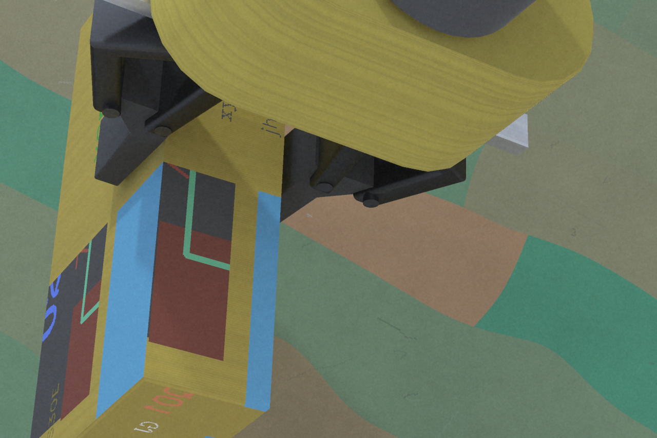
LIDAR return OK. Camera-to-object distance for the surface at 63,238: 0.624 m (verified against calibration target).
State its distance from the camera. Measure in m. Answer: The stated value is 0.624 m.
